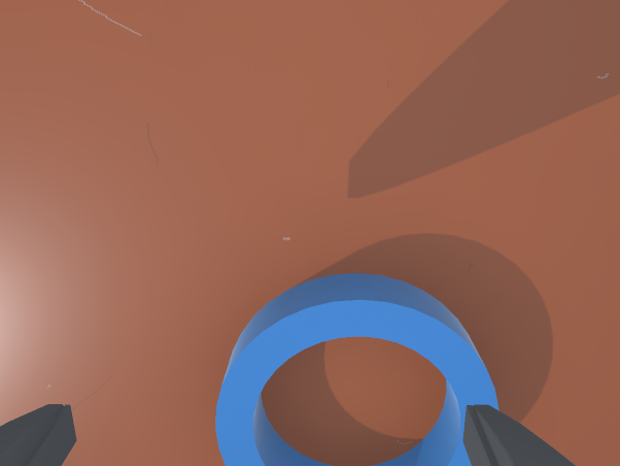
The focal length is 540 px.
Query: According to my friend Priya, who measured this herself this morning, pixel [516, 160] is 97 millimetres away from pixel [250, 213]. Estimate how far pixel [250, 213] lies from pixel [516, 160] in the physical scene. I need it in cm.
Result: 9.7 cm.
